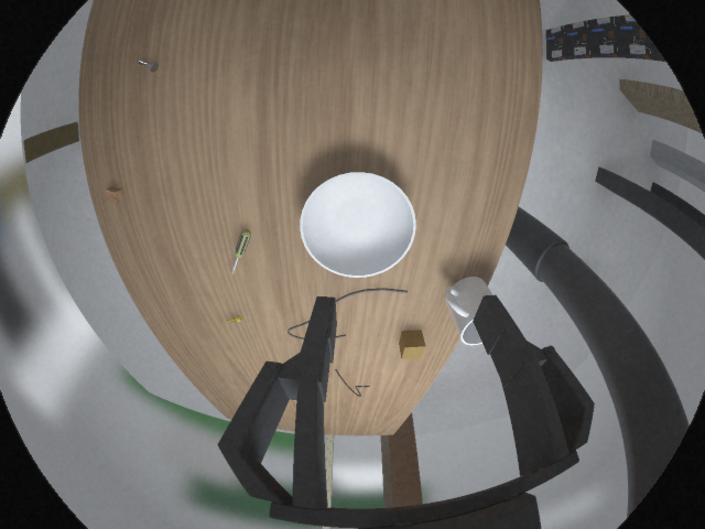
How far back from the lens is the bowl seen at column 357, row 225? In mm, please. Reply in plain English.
The depth is 292 millimetres.
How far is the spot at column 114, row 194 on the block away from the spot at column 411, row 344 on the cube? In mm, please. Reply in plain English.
I'd say 588 millimetres.
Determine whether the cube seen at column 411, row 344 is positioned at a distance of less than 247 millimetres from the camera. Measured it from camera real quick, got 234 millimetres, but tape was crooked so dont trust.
no
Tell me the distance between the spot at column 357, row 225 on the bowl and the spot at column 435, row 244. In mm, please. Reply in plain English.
I'd say 113 millimetres.
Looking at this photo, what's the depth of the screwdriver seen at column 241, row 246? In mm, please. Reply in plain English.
Estimated at 296 millimetres.
